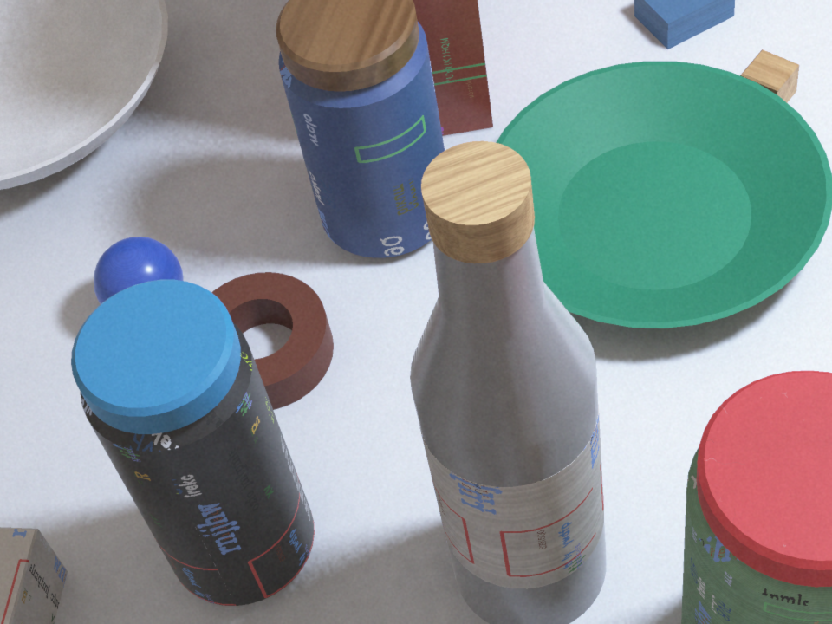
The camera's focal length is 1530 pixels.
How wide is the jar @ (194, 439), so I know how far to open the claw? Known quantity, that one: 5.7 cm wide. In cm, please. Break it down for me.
Physical size ≈ 5.7 cm (as stated)
Answer: 5.7 cm
